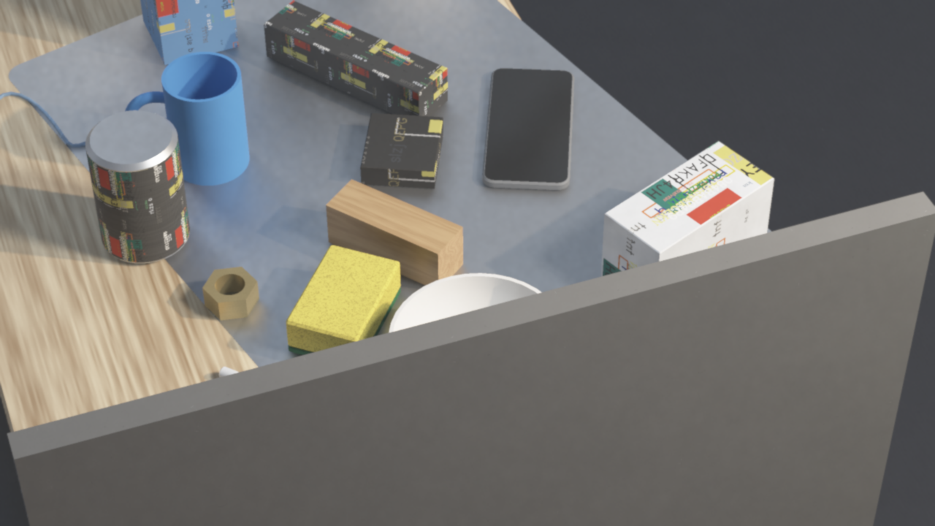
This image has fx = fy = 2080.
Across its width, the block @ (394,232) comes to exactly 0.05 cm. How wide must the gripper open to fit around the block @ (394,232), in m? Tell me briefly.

0.05 cm can't be right. It looks like about 0.05 m.

